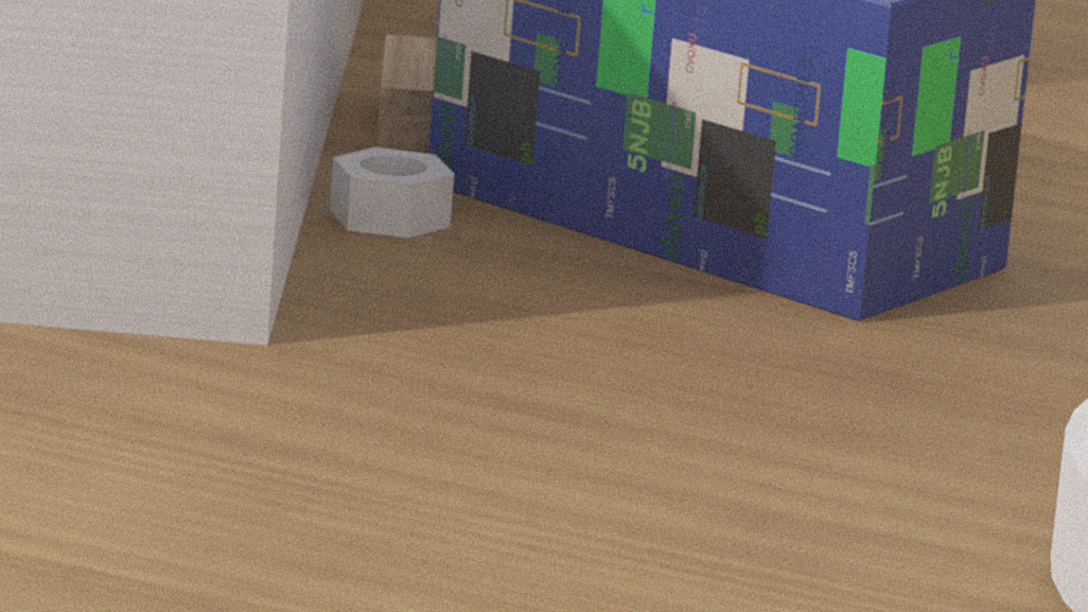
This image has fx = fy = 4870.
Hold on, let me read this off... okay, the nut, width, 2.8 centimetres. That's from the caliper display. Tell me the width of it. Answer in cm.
2.8 centimetres.

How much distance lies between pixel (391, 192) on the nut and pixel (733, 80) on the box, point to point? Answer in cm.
8.4 centimetres.

